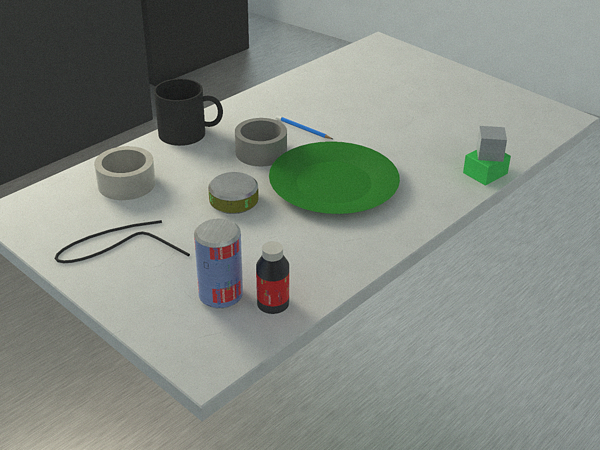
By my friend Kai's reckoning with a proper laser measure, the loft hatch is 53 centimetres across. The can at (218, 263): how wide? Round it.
approx. 6 centimetres
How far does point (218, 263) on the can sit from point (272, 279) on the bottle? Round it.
approx. 8 centimetres
